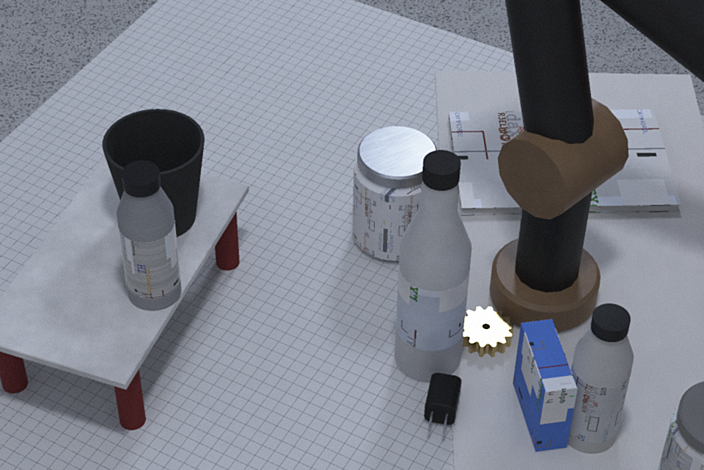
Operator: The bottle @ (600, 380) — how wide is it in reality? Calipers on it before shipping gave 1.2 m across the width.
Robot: That 1.2 m doesn't fit this picture. I'd estimate 0.045 m.
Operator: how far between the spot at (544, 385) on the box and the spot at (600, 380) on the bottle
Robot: 0.046 m
